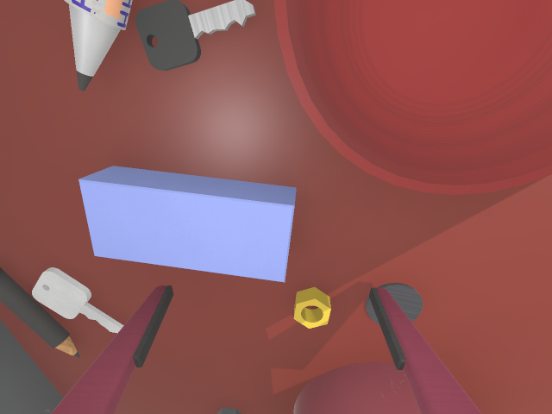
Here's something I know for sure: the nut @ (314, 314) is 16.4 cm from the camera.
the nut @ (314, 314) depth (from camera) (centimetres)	16.4
